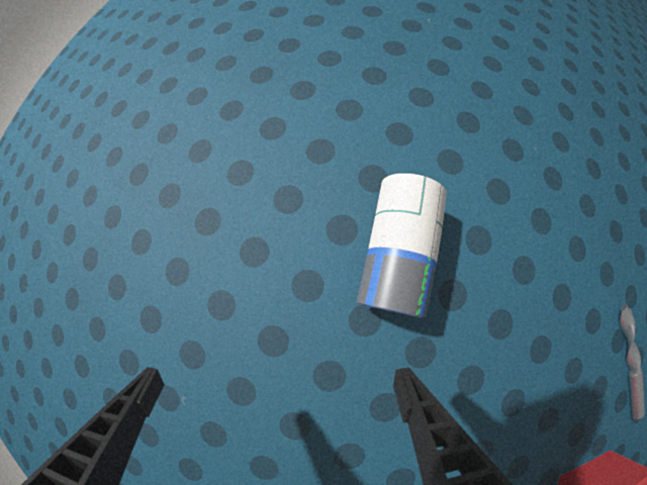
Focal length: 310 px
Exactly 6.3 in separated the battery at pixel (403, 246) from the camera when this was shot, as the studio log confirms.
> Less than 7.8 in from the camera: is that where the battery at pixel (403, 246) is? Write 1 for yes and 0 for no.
1
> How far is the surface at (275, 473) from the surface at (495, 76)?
14.9 in
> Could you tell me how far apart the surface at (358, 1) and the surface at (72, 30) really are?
116.9 in
